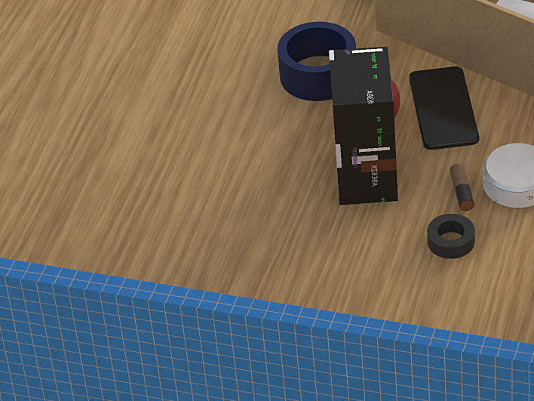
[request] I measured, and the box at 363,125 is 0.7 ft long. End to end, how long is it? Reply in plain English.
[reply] From what you told me, 0.7 ft.
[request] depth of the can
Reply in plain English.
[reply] That's 10.3 ft.
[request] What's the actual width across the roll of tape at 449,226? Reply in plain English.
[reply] 0.2 ft
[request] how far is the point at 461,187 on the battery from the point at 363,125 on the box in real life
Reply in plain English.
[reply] 0.6 ft
